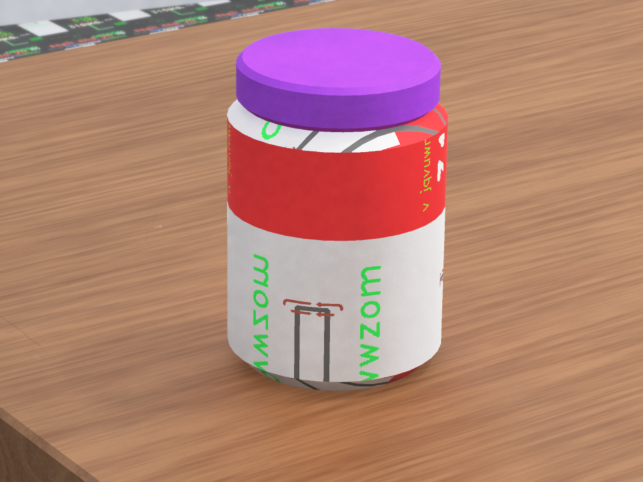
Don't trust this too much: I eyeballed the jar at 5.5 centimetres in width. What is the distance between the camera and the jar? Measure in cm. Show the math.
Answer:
Physical span ≈ 7.1 cm
Edge pixels: (227, 209), (444, 209)
Span in pixels = 444 - 227 = 217 px
Focal length ≈ 2570 px
Distance from the camera = focal length * physical span / span in pixels = 2570 * 7.1 / 217 = 84.1 cm
